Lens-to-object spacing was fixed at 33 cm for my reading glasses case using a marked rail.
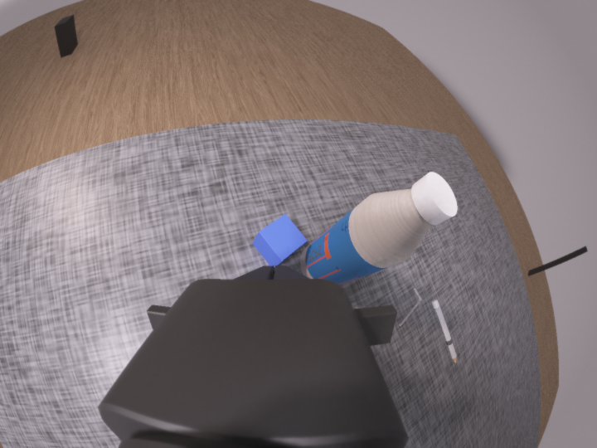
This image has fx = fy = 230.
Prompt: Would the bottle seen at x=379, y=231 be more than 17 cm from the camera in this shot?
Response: no

